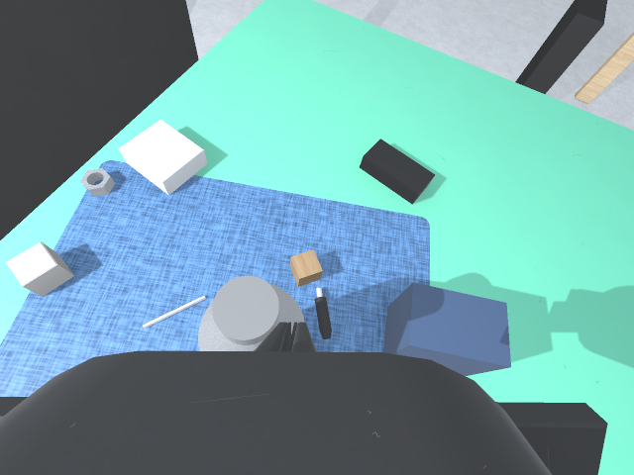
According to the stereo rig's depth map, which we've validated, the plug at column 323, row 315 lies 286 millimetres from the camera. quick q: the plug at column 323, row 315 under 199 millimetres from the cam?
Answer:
nope
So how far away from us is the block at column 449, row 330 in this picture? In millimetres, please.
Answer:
235
